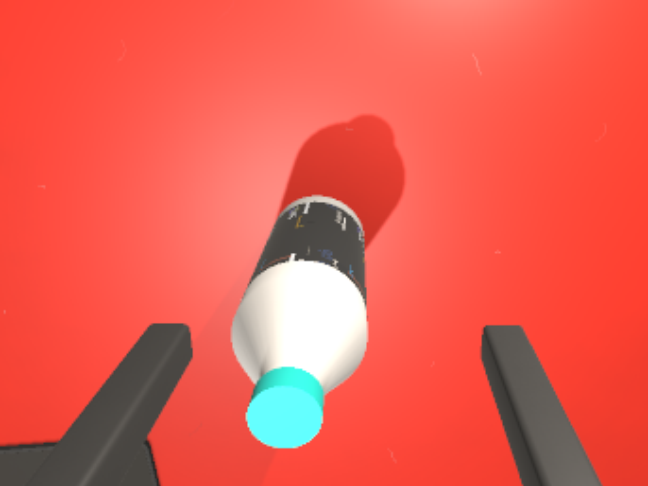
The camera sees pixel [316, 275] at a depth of 26.9 cm.
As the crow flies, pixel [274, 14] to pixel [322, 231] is 14.7 cm.
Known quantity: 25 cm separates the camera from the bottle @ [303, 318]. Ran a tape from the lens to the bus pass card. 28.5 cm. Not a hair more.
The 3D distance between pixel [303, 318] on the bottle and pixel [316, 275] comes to 2.7 cm.
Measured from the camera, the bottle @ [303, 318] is 25 cm away.
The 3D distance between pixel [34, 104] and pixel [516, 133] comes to 32.9 cm.
